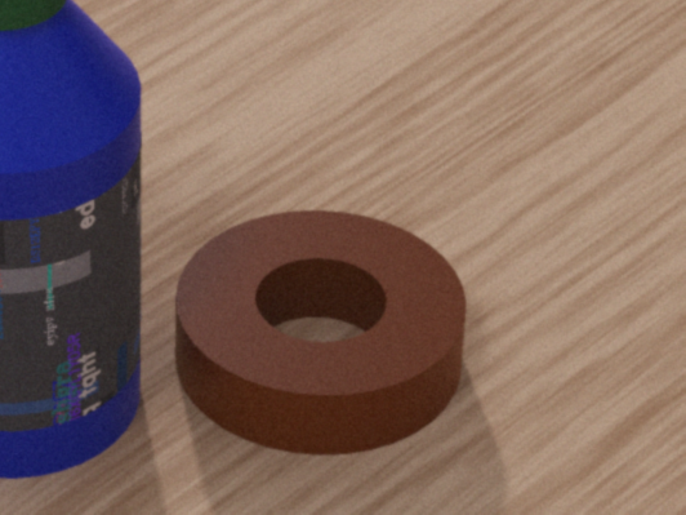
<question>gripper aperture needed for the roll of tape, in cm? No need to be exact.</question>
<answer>The width across the roll of tape works out to 7 centimeters.</answer>
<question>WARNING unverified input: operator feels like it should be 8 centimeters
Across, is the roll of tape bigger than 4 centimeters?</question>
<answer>yes</answer>
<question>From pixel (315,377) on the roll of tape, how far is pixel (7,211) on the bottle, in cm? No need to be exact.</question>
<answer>The segment joining pixel (315,377) on the roll of tape and pixel (7,211) on the bottle has a length of 9 centimeters.</answer>
